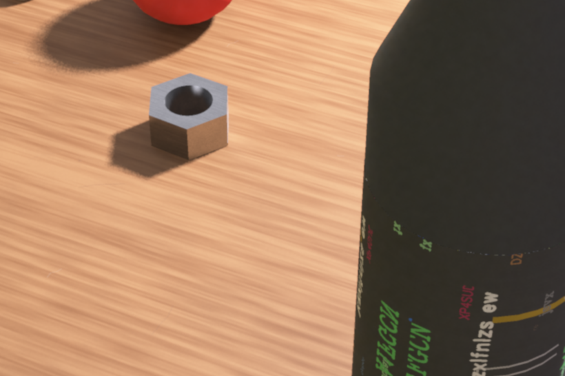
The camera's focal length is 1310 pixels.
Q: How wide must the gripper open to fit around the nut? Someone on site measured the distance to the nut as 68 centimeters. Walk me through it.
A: Distance ≈ 68.0 cm (given)
Edge pixels: (149, 116), (228, 116)
Span in the image = 228 - 149 = 79 px
Physical span = distance · span in the image / focal length = 68.0 · 79 / 1310 = 4.1 cm
